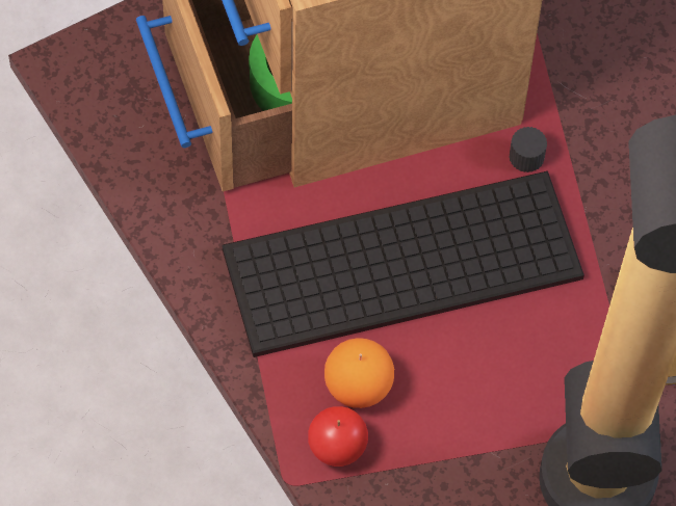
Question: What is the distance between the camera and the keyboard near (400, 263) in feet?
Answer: 9.1 feet.

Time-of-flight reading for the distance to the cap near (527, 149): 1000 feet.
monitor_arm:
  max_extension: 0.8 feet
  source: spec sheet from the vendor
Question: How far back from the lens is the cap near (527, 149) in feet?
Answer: I think there's been a mix-up: it looks like 9.3 feet, not 1000 feet.

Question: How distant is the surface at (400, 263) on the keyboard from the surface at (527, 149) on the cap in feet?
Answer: 0.6 feet.

